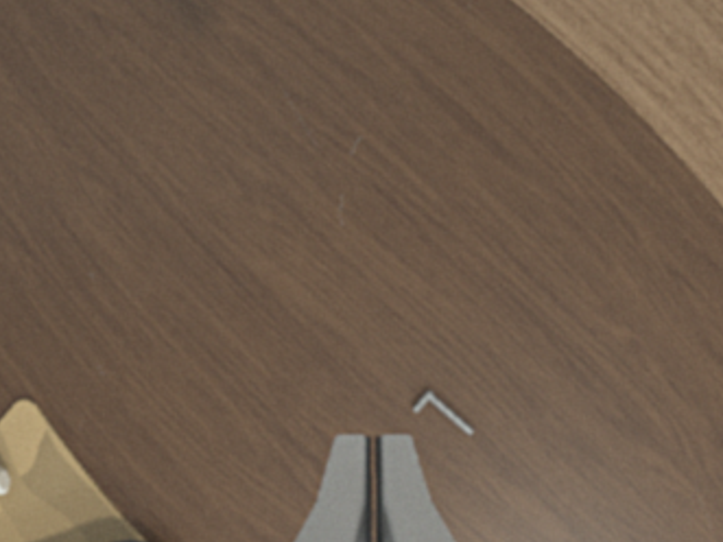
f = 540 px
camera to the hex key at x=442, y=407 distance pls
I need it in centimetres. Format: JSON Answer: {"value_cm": 28.4}
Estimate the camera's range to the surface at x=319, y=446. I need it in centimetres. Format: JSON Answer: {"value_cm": 29}
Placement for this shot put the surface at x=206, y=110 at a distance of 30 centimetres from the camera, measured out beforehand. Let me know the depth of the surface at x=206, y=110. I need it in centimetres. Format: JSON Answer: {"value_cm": 30}
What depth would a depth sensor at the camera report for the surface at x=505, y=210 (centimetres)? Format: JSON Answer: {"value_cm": 29}
